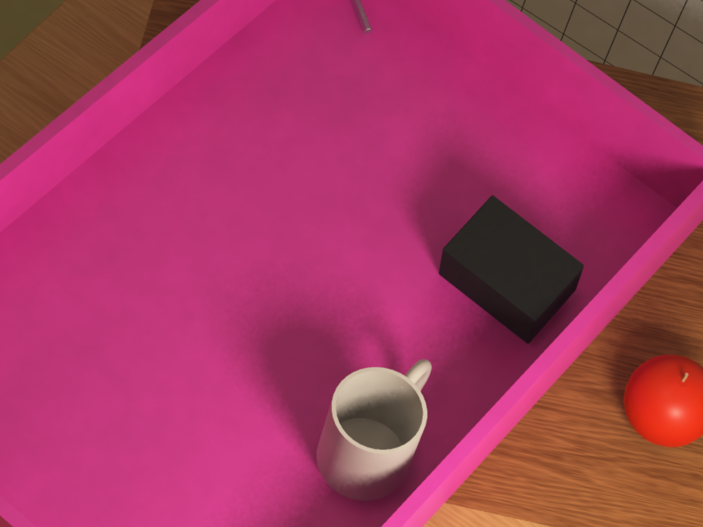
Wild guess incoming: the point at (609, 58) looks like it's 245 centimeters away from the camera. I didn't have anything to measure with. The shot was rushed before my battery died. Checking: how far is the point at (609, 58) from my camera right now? Approximately 203 centimeters.
